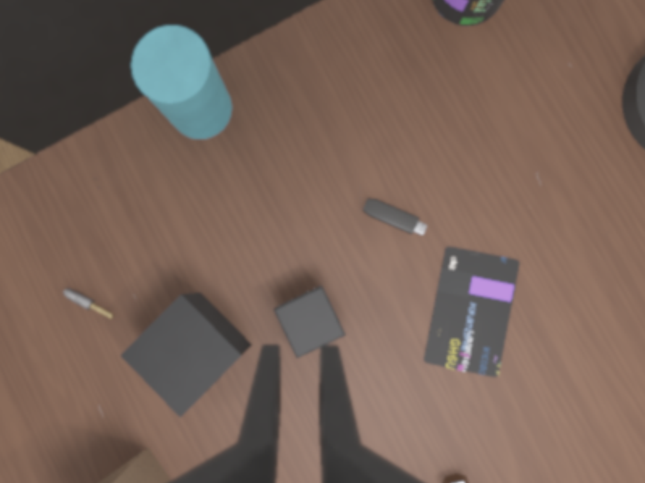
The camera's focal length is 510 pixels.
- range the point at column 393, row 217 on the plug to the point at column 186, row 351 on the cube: 17 centimeters.
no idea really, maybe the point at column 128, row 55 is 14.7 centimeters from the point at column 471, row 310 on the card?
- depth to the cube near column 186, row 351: 30.9 centimeters.
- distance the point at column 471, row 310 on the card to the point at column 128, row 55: 75.4 centimeters.
